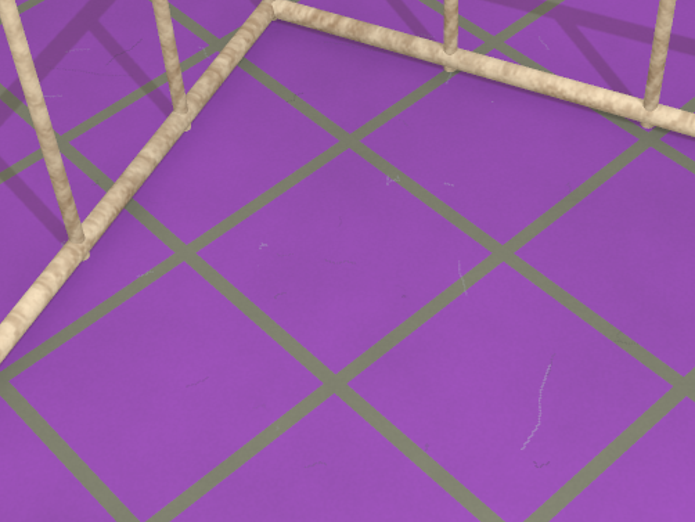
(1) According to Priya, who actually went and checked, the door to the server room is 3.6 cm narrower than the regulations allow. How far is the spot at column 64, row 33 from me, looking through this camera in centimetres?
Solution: 36.3
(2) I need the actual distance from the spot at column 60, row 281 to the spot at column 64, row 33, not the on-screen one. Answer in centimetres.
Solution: 9.1
